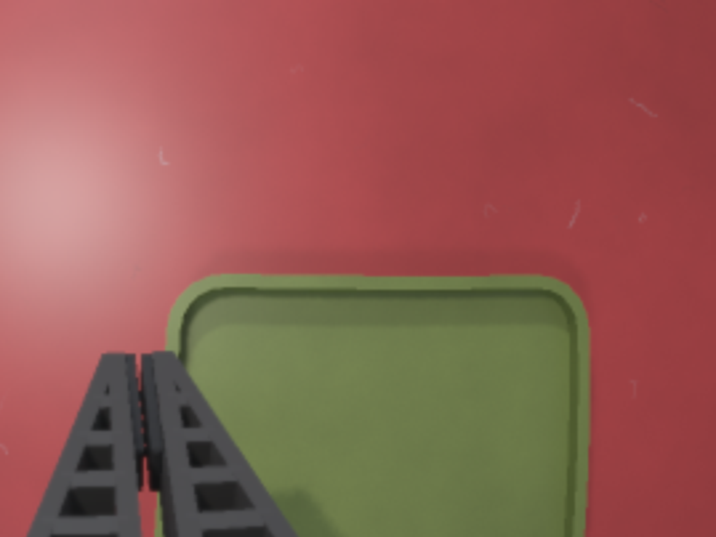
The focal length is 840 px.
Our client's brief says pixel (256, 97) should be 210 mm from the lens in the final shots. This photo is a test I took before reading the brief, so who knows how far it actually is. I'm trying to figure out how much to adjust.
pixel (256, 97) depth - 281 mm.
